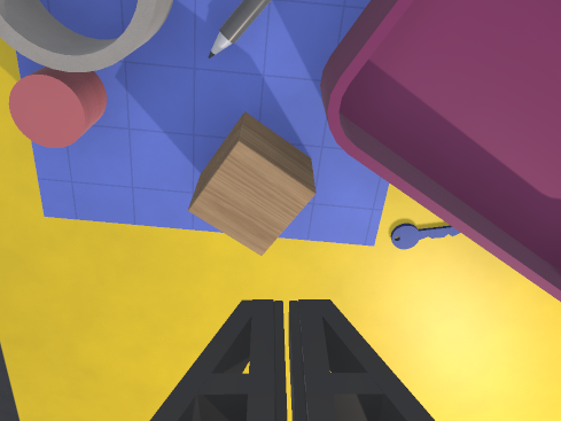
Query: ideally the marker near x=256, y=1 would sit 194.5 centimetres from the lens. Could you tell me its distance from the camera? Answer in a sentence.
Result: Relative to the camera, the marker near x=256, y=1 sits at a depth of 26.6 centimetres.
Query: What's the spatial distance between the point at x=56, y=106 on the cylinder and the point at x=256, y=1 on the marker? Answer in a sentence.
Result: Measured point to point, the point at x=56, y=106 on the cylinder and the point at x=256, y=1 on the marker are 12.4 centimetres apart.
